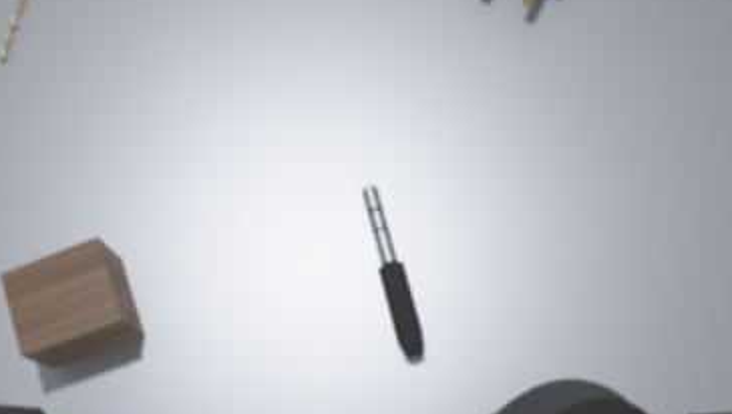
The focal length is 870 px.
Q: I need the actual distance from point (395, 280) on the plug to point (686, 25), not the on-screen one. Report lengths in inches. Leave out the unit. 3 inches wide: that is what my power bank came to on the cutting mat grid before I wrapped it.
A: 6.4
